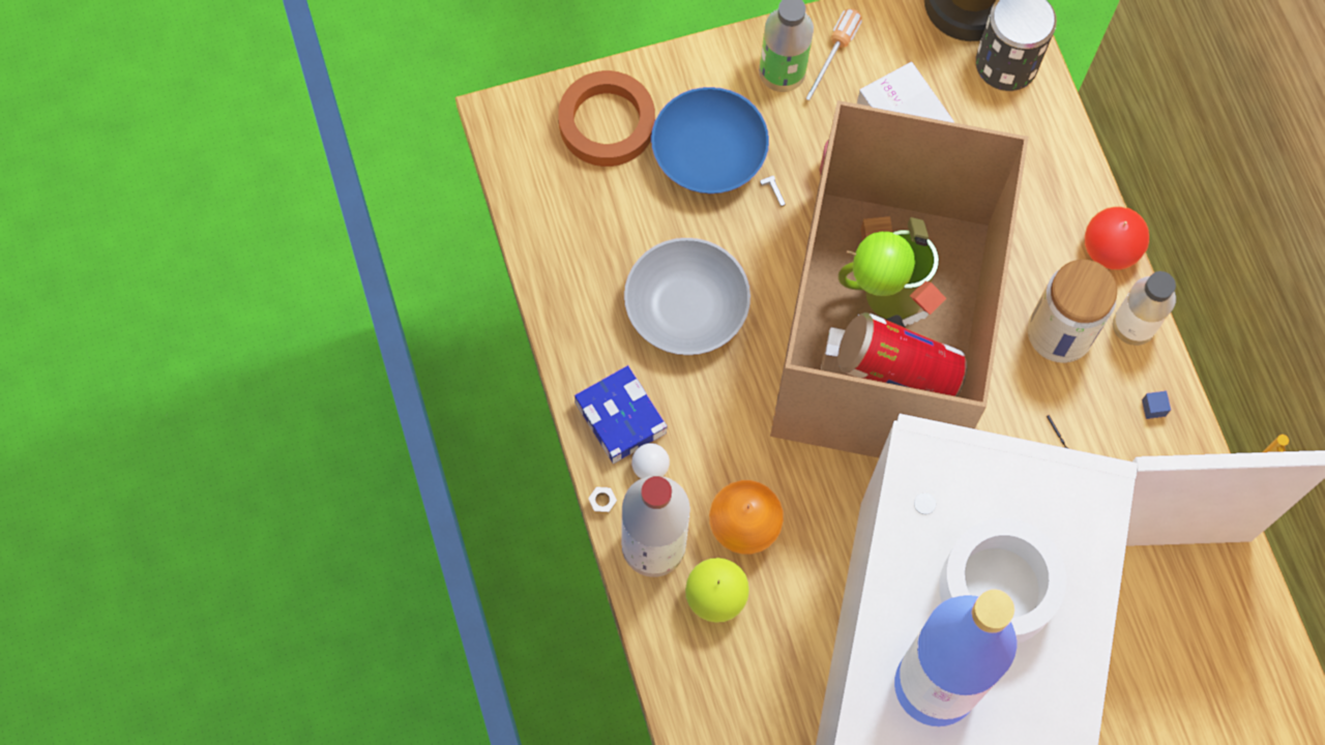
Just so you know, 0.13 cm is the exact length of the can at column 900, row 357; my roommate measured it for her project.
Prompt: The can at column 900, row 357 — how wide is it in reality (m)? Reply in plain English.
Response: That'd be about 0.06 meters.

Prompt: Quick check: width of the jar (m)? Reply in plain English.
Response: About 0.07 meters across.

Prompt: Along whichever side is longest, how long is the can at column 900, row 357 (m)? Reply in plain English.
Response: Roughly 0.13 meters. The 0.13 cm figure must have the wrong number or unit.

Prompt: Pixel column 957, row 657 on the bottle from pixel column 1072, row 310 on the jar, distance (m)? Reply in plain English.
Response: Somewhere around 0.61 meters.

